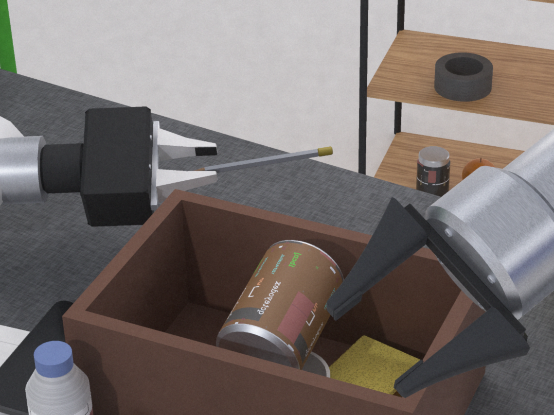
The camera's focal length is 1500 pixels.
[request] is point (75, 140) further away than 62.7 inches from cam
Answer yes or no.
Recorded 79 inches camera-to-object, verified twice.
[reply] Yes.
